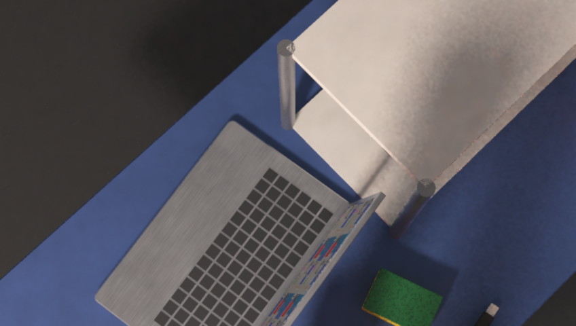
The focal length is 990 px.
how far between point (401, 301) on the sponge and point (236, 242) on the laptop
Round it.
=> 24 cm
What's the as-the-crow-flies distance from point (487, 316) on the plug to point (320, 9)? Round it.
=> 50 cm
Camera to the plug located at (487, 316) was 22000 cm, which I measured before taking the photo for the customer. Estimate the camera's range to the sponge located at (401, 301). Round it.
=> 133 cm
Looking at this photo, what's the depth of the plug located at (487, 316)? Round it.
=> It looks closer to 135 cm, so I'd double-check that 22000 cm.
